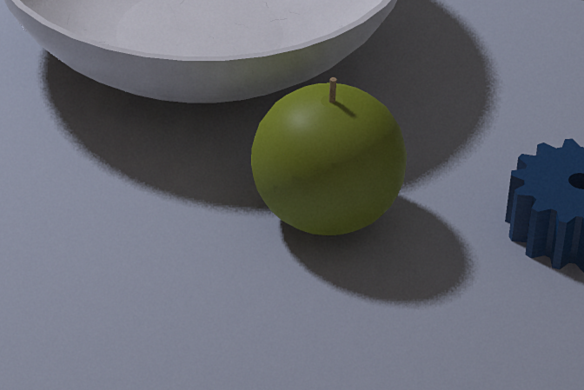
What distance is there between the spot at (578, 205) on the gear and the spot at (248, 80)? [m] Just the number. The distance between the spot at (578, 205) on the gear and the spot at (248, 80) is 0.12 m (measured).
0.12
